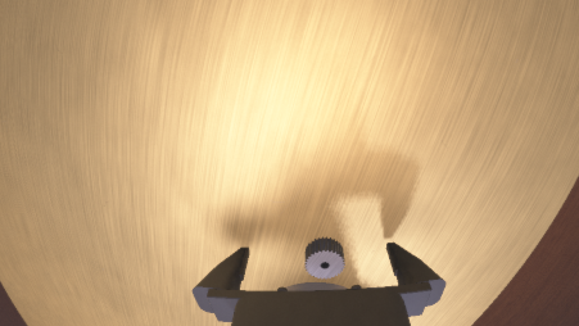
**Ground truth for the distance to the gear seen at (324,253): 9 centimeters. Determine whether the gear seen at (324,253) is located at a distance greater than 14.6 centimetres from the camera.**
no

